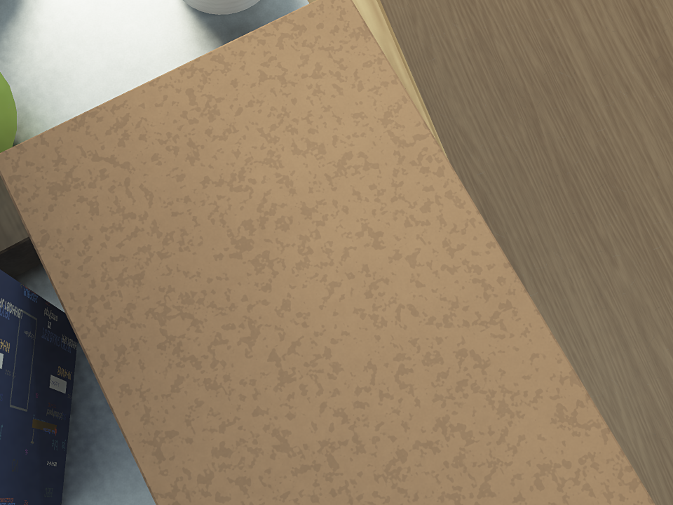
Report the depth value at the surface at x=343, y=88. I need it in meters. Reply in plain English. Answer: It's 0.333 metres away.
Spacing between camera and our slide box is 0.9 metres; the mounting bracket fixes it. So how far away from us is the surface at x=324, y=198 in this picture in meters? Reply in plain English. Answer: I'd estimate 0.323 metres.
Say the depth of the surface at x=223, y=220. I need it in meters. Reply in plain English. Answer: Estimated at 0.322 metres.
